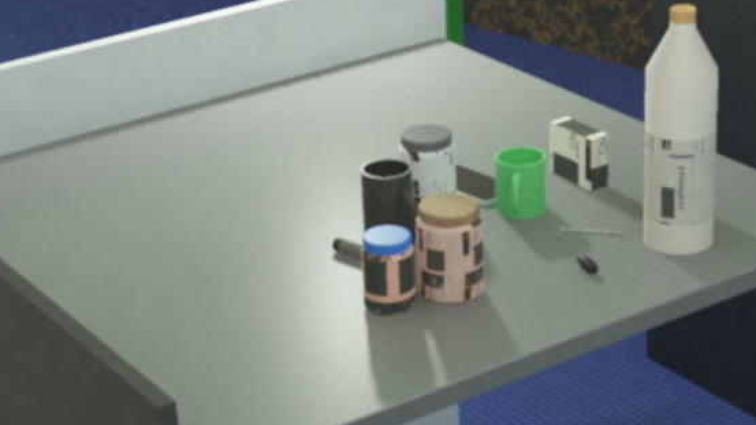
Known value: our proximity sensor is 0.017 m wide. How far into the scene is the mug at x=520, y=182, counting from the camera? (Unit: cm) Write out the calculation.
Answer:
True size ≈ 6.3 cm
Edges: (496, 183), (544, 183)
Apparent size = 544 − 496 = 48 px
Focal length ≈ 1900 px
Distance = focal length × true size / apparent size = 1900 × 6.3 / 48 = 249.4 cm
